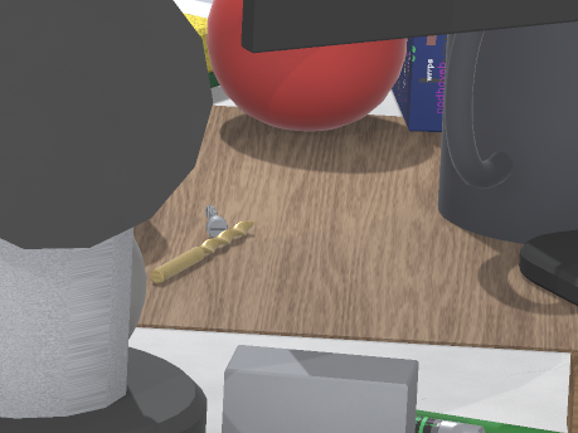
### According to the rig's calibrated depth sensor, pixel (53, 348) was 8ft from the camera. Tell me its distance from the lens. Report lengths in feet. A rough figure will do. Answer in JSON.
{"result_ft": 8}

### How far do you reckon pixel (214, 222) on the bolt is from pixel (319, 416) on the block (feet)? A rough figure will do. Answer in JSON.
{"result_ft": 1}

